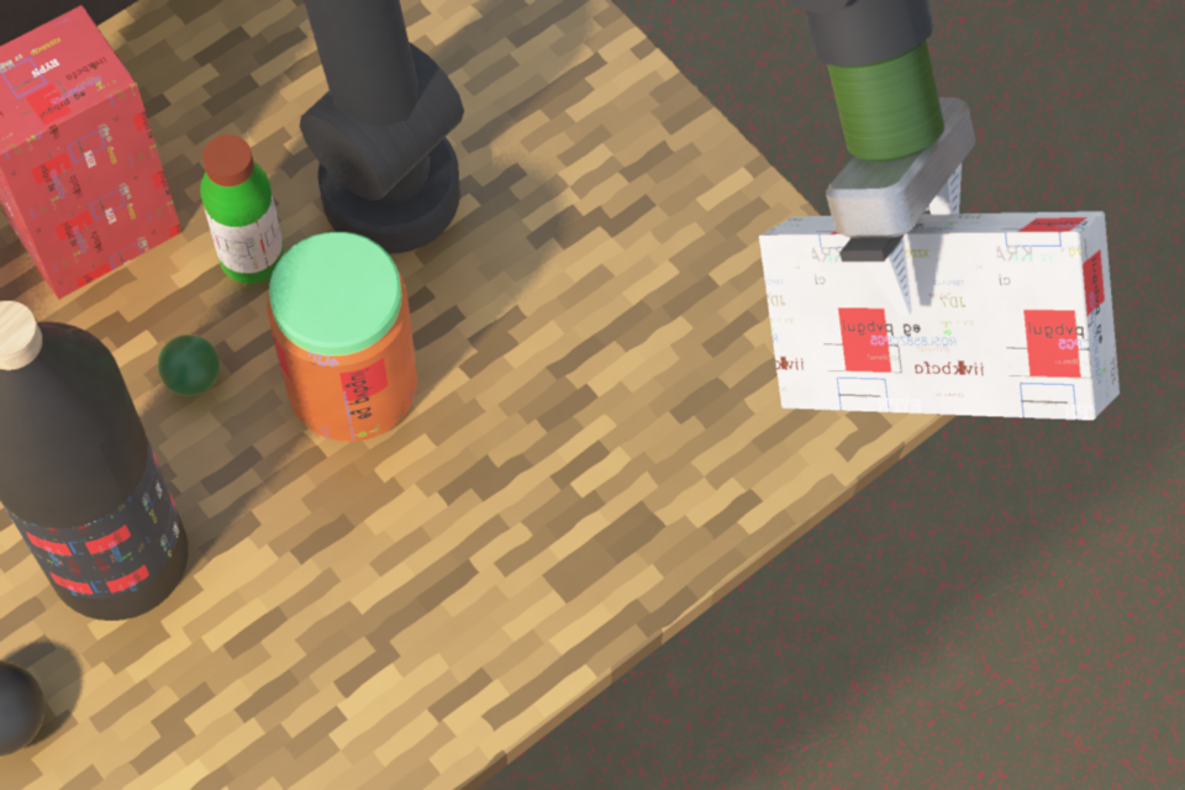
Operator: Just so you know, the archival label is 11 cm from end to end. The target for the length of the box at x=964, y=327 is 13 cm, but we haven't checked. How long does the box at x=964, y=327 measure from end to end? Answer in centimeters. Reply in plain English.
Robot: Maybe 16.9 cm.
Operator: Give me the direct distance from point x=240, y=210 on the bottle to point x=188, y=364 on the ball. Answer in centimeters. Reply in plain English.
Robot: Around 10.3 cm.
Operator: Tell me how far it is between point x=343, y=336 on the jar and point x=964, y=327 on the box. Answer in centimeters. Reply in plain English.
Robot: 39.4 cm or so.
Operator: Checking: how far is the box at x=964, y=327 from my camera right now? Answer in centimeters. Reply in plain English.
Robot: Roughly 100.3 cm from the viewpoint.
